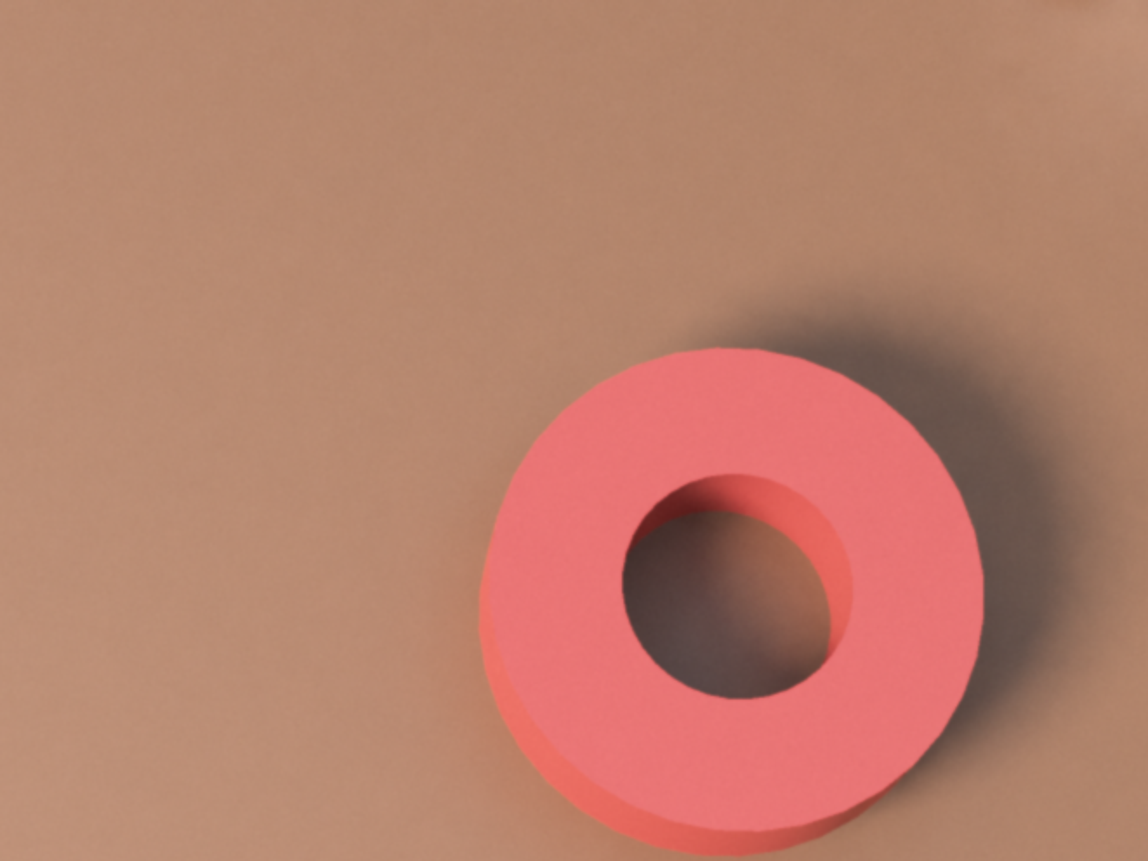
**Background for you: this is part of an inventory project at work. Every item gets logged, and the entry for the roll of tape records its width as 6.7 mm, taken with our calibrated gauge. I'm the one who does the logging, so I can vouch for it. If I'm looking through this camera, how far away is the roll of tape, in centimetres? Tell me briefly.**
About 50.6 centimetres.

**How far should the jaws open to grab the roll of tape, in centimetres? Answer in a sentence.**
About 6.7 centimetres, going by the photo. Is 6.7 mm a typo?

